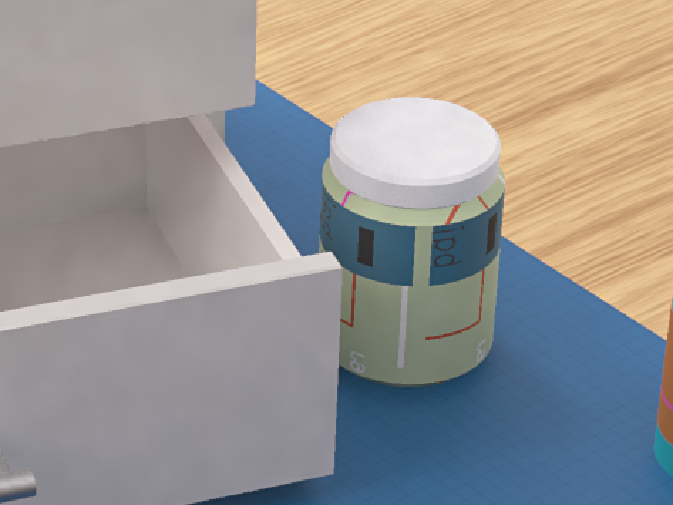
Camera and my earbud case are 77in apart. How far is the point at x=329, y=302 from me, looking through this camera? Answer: 42.1in
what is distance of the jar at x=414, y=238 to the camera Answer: 45.1in
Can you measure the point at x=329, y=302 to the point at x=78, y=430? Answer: 4.3in
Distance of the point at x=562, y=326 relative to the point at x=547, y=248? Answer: 64.1in
